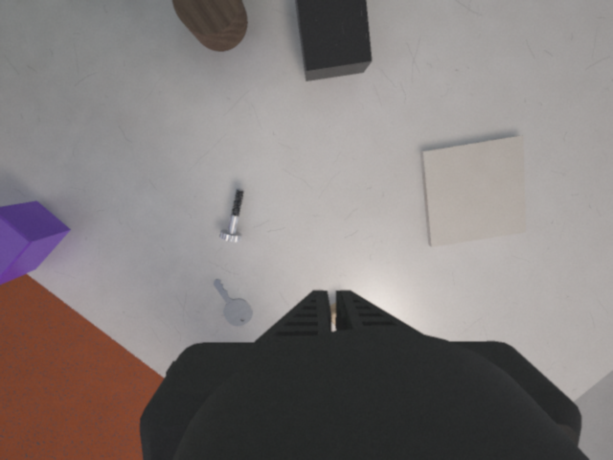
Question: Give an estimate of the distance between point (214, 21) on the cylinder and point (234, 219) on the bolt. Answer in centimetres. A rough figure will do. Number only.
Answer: 15

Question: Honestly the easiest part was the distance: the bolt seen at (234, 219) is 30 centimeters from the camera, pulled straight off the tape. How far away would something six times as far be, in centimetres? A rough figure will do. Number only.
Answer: 180

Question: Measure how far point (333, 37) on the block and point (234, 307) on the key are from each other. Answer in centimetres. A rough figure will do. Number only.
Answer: 25

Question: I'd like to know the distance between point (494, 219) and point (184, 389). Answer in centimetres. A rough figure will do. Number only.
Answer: 31

